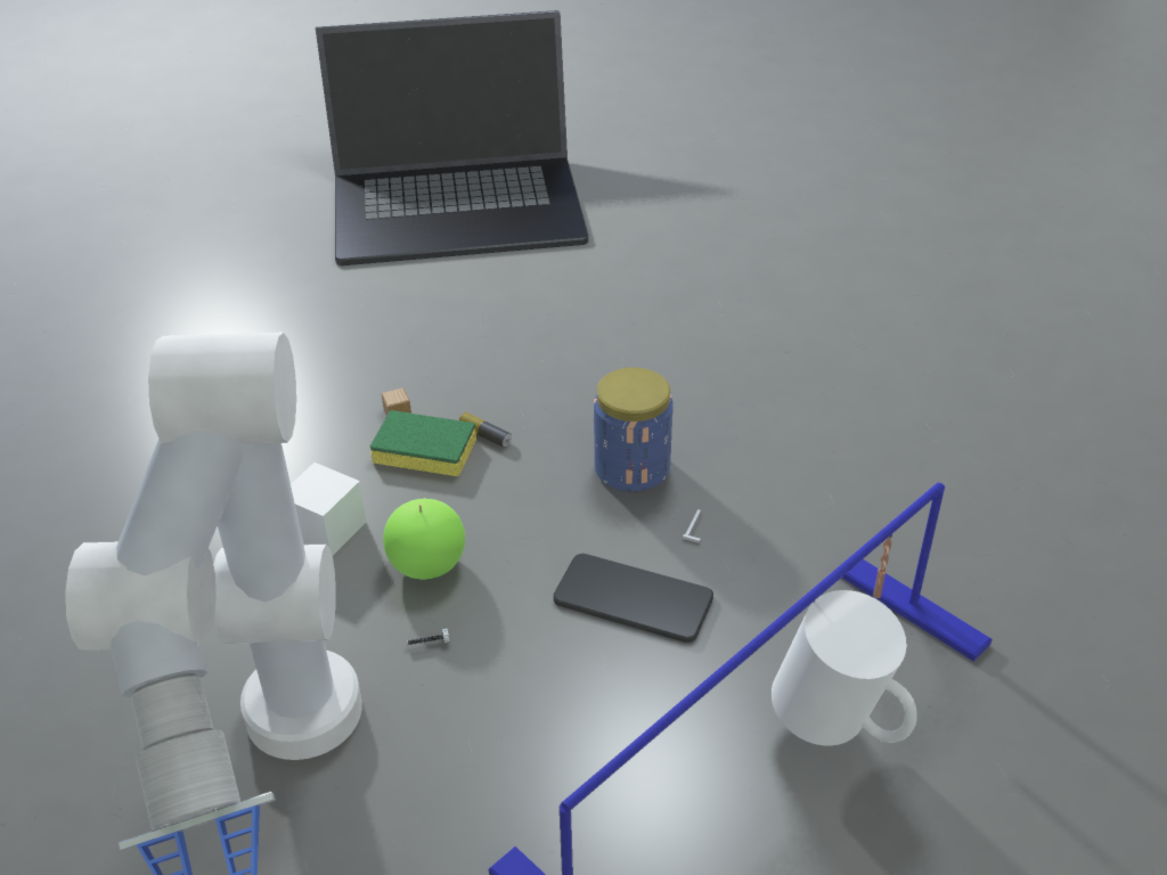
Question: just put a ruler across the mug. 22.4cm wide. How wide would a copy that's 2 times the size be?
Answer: 44.8cm

